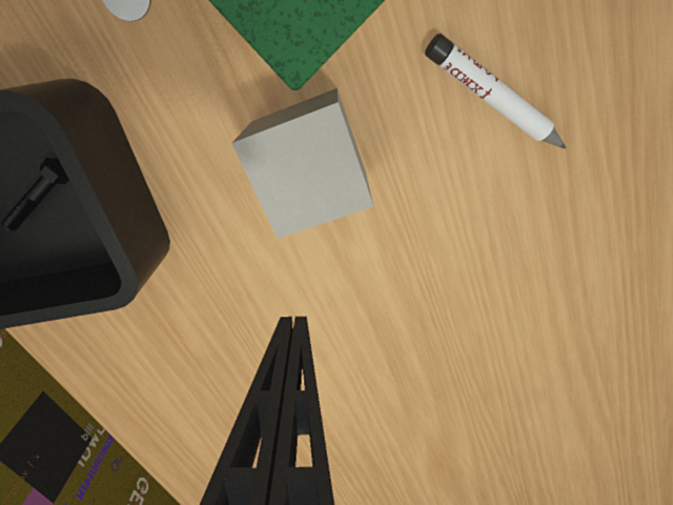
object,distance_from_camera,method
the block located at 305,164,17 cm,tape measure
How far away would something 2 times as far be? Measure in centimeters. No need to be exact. 34 cm
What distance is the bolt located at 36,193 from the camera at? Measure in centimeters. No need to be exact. 21 cm
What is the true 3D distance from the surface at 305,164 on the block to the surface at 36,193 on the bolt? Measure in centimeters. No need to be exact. 15 cm
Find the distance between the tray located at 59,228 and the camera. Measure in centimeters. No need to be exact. 23 cm
